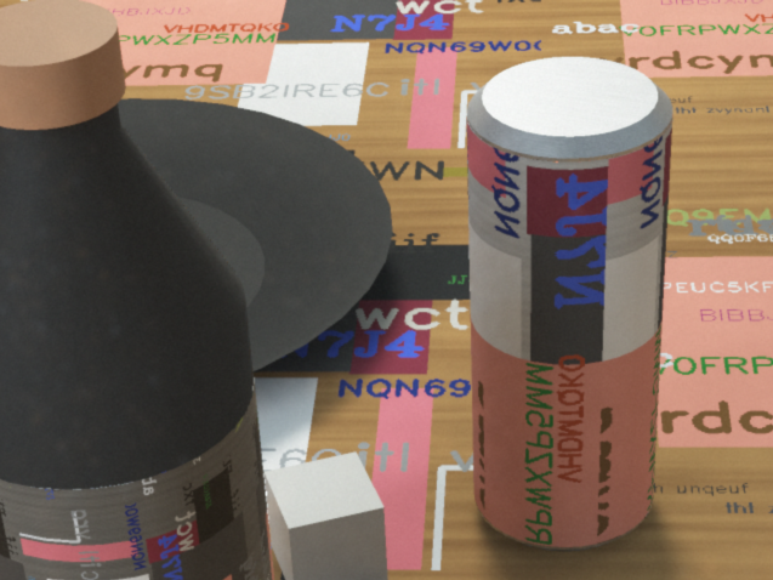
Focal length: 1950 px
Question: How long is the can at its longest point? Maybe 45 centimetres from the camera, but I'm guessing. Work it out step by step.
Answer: Depth ≈ 53.7 cm
Edges: (547, 549), (572, 57)
Span in pixels = √((572 − 547)² + (549 − 57)²) = 493 px
Physical span = depth × span in pixels ÷ focal length = 53.7 × 493 ÷ 1950 = 13.6 cm
